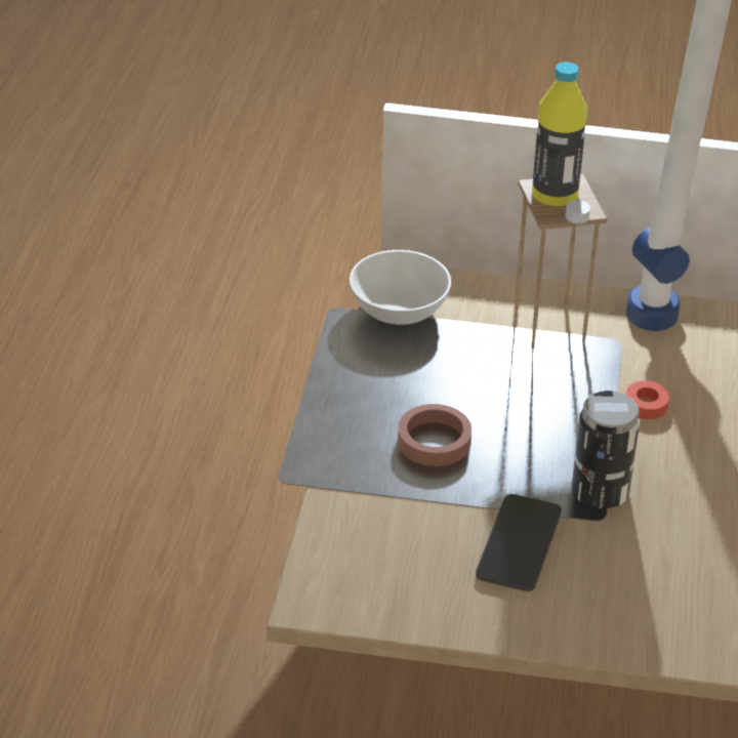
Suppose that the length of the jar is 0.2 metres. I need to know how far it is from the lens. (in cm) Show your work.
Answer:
Real size ≈ 20.0 cm (your figure)
Edge pixels: (598, 508), (613, 391)
Size in pixels = √((613 - 598)² + (508 - 391)²) = 118 px
Focal length ≈ 1830 px
Depth = focal length · real size / size in pixels = 1830 · 20.0 / 118 = 310.2 cm
